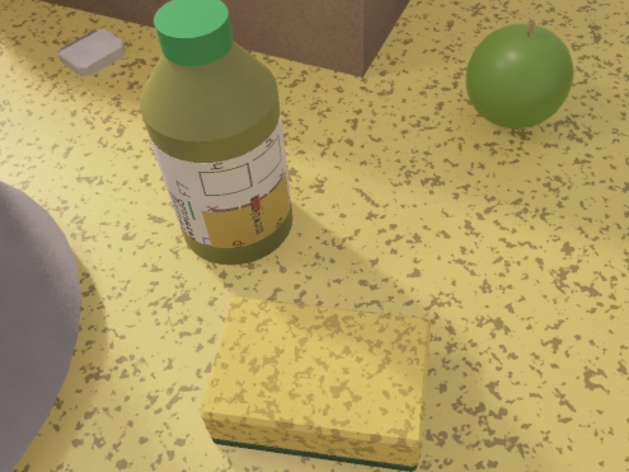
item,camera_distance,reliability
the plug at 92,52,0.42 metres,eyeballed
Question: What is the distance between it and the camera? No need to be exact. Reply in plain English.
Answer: Around 0.45 metres.

